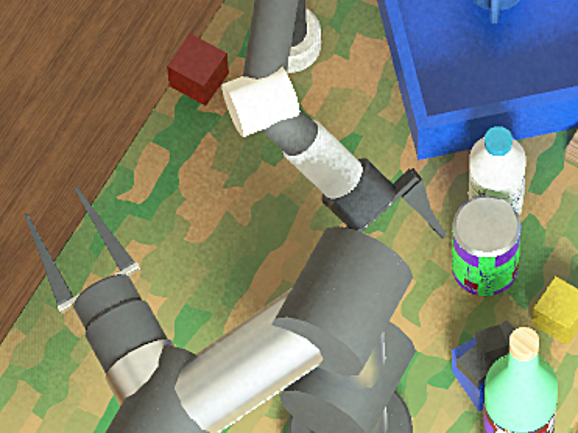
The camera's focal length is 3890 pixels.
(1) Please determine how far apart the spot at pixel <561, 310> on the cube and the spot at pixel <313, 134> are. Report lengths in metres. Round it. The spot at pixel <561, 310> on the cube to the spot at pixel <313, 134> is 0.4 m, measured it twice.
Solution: 0.4 m
